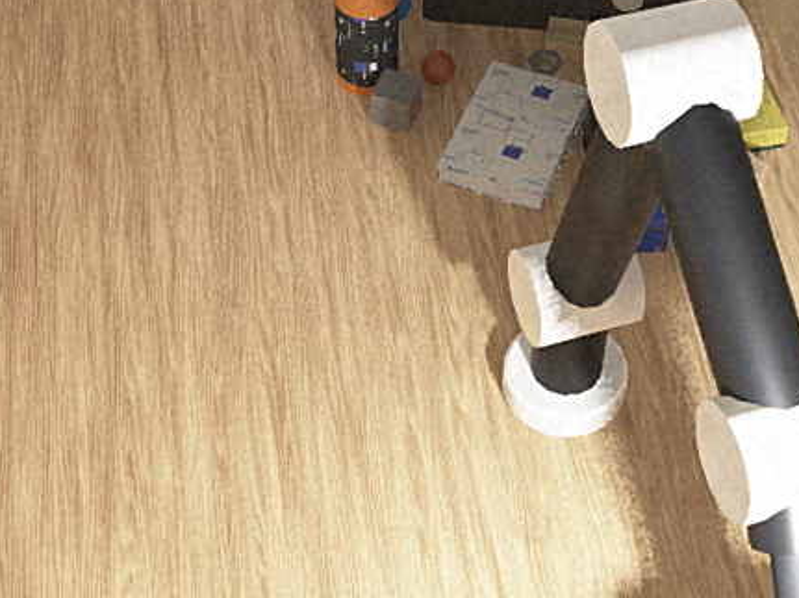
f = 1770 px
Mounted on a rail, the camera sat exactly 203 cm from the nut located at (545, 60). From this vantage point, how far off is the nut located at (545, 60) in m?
2.03
